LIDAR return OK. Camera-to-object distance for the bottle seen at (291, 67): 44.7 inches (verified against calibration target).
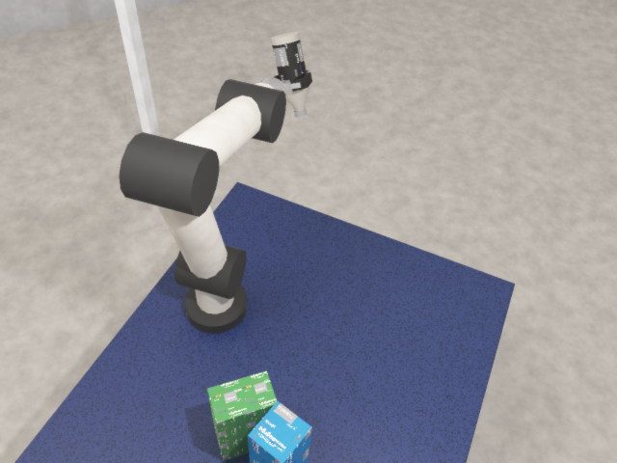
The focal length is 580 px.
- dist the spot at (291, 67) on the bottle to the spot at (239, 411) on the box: 26.3 inches
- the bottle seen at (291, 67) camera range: 44.7 inches
